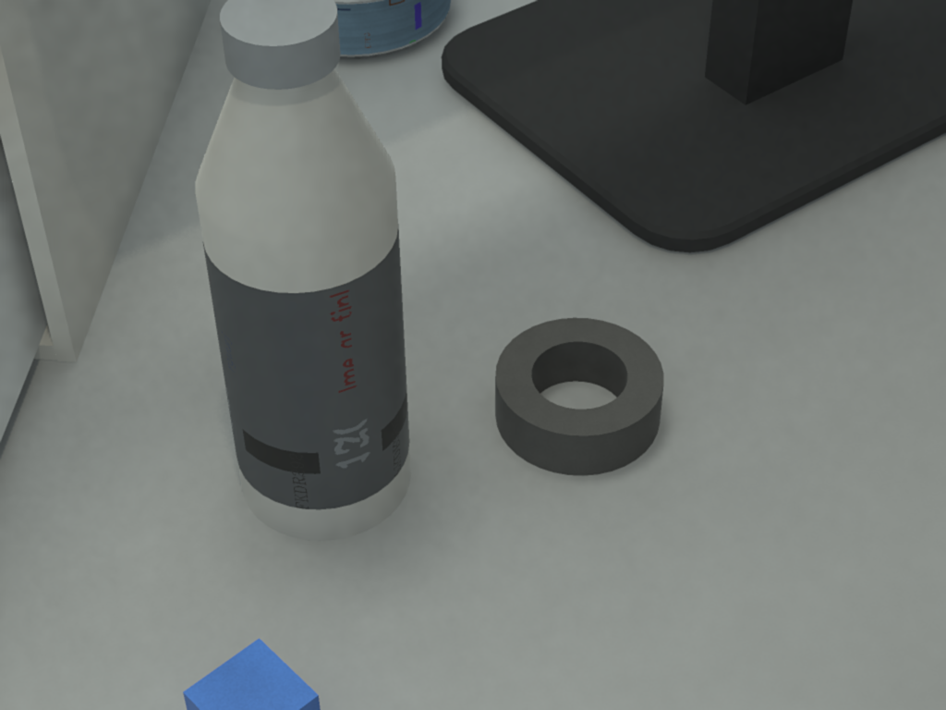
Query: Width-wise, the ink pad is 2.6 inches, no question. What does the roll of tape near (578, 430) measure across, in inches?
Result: approximately 2.1 inches
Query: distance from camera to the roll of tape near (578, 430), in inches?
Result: approximately 21.1 inches
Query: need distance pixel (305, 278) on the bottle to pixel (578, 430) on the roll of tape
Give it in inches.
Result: approximately 4.9 inches
